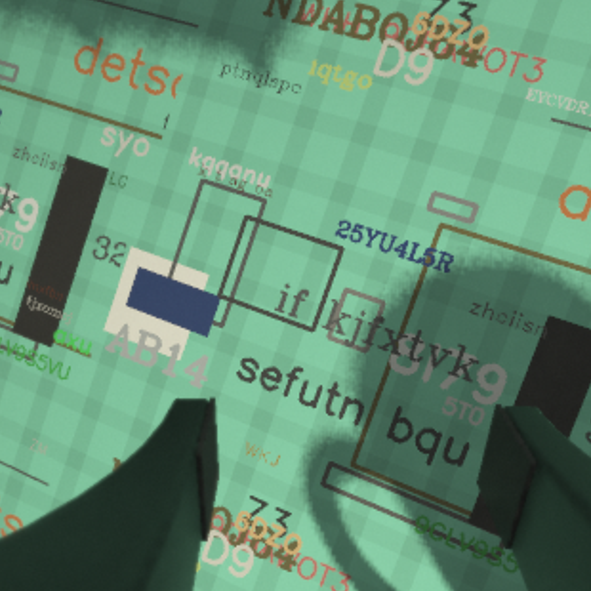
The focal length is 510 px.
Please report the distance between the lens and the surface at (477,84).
Around 0.181 meters
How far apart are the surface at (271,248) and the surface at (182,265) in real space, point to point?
Around 0.036 meters
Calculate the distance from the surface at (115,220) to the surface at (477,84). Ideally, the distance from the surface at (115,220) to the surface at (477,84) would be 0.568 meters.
Around 0.144 meters
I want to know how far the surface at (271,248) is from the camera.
Around 0.192 meters
